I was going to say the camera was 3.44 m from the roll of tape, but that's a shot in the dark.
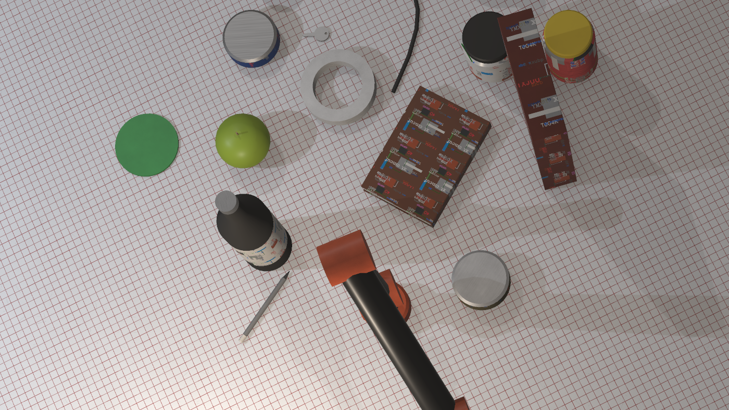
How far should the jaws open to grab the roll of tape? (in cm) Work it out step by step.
Distance ≈ 317.8 cm
Opposite edges: (305, 103), (372, 70)
Apparent size = √((372 − 305)² + (103 − 70)²) = 75 px
Focal length ≈ 2100 px
True size = distance × apparent size ÷ focal length = 317.8 × 75 ÷ 2100 = 11.3 cm
